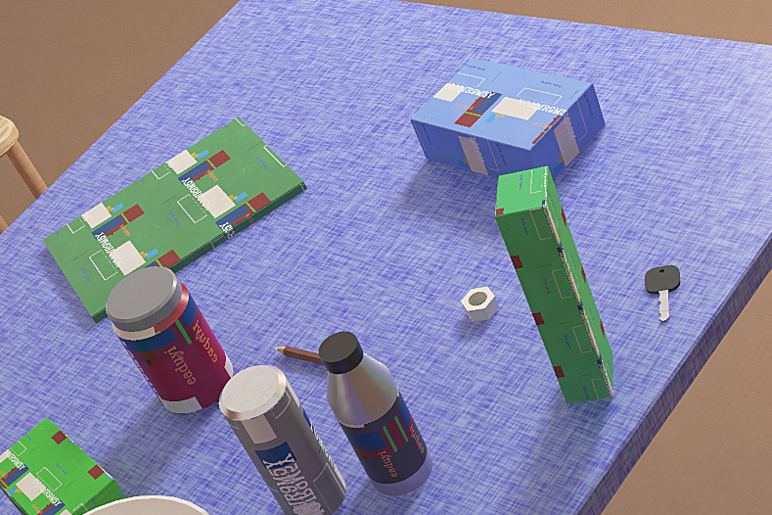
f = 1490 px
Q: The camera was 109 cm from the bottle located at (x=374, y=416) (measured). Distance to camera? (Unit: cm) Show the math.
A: Depth: about 109.0 cm (from the question)
Answer: 109.0 cm
